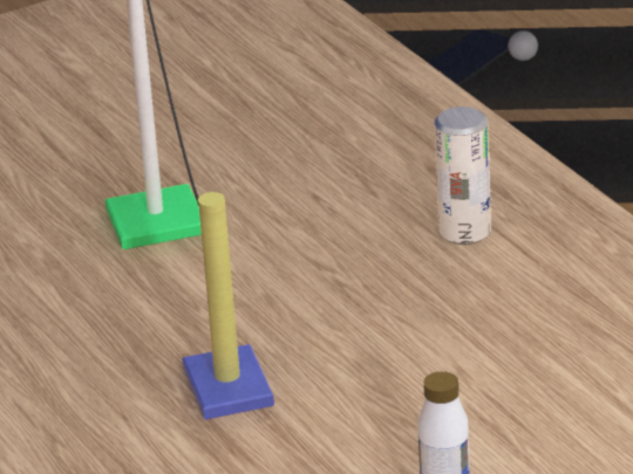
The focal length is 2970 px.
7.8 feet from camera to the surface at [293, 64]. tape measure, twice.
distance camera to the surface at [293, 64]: 7.8 feet
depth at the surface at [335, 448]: 6.3 feet
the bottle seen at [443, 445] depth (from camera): 6 feet
